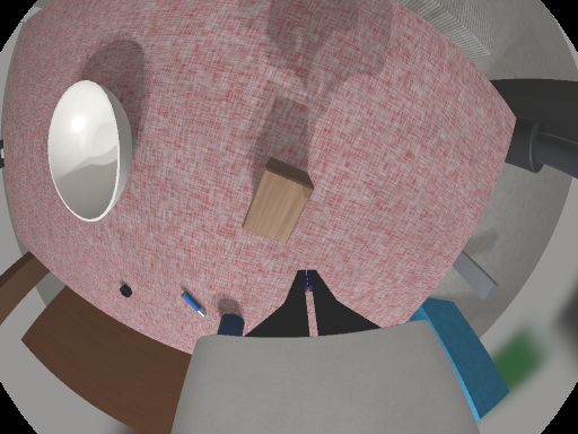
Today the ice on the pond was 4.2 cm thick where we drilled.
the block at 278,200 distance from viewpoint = 13.6 cm
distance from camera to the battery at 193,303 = 24 cm
